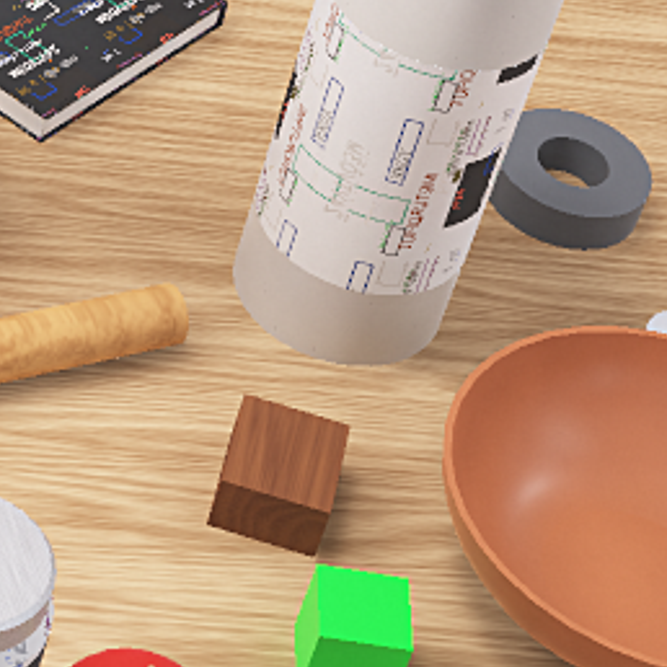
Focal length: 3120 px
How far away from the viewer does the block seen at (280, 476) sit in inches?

45.6

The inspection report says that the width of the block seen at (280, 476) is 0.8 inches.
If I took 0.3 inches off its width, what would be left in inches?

0.5

